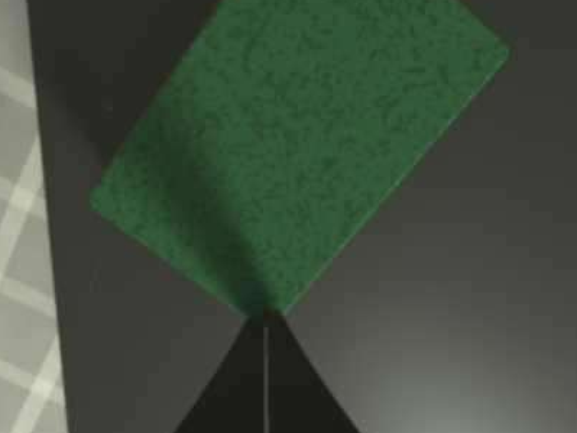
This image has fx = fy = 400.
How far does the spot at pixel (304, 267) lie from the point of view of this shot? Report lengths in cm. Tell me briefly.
Somewhere near 12.5 cm.
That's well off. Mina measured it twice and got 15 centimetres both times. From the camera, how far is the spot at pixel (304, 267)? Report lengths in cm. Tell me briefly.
Based on your figure, 15 cm.
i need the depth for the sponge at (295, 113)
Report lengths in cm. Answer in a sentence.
The camera is 13.6 cm from the sponge at (295, 113).
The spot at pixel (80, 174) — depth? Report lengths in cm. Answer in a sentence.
It's 17 cm away.
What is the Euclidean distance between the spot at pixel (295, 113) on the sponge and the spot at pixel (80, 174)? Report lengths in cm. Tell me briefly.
Straight line: 10.2 cm.
